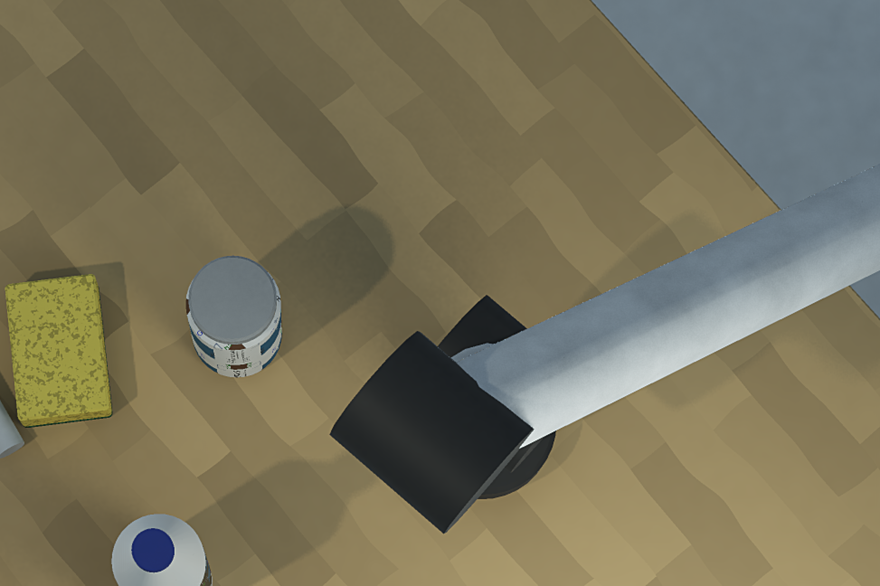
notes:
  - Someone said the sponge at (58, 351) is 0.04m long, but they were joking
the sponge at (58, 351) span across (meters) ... 0.07
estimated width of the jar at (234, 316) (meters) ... 0.07
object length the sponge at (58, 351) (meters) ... 0.12
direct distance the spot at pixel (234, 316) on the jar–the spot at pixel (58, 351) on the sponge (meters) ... 0.17
